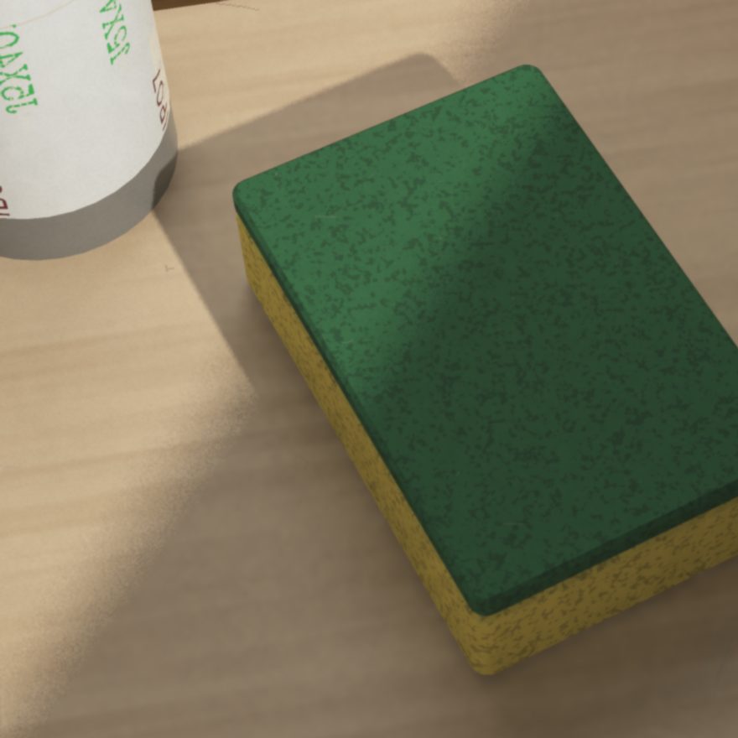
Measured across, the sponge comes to 8 cm.
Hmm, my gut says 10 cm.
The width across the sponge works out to 8 cm.
